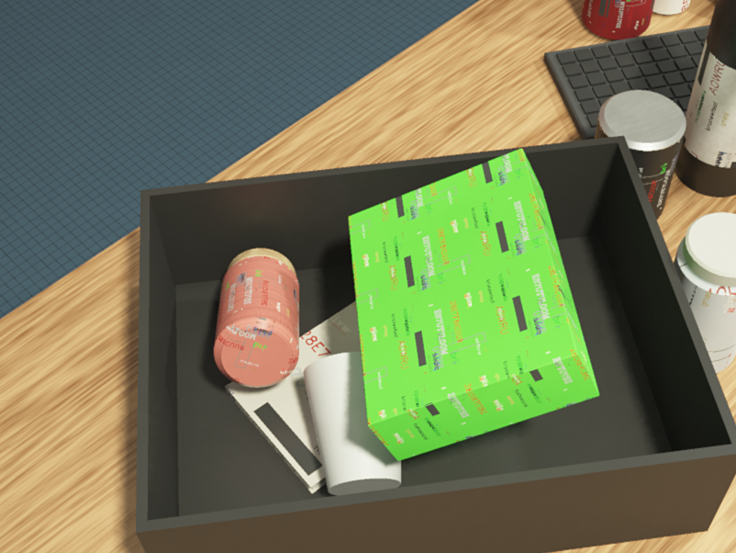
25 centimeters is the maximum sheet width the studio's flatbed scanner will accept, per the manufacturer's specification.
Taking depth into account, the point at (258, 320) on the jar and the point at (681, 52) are 57 centimeters apart.
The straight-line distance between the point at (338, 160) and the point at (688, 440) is 44 centimeters.
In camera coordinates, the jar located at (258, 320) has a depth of 80 centimeters.
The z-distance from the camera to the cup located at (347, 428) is 78 centimeters.
